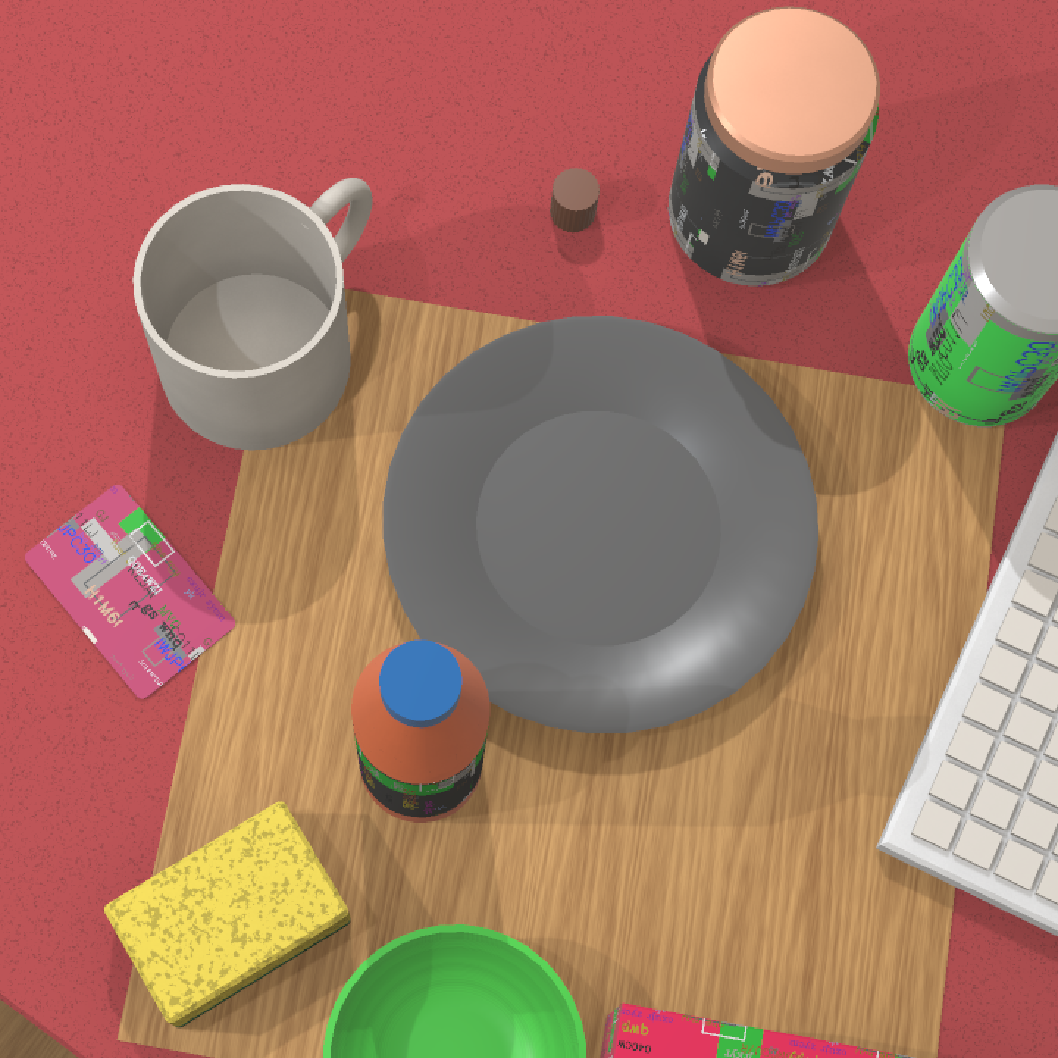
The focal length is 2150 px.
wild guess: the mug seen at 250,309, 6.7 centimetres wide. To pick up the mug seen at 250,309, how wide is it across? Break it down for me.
Depth ≈ 90.4 cm
Edge pixels: (138, 313), (346, 313)
Apparent span = 346 - 138 = 208 px
True span = depth * apparent span / focal length = 90.4 * 208 / 2150 = 8.7 cm
